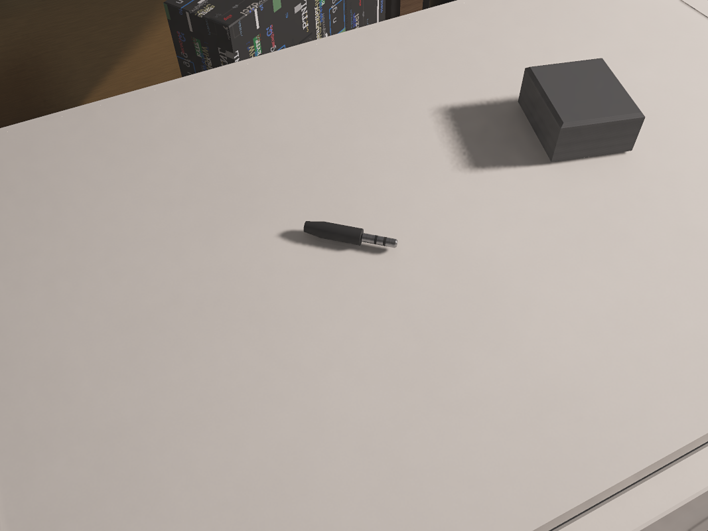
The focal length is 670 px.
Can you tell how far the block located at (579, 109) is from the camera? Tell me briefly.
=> About 10.8 inches.
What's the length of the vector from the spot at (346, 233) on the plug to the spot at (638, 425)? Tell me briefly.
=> approx 4.7 inches
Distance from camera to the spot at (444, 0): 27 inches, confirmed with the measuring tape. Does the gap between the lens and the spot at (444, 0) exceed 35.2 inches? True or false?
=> false
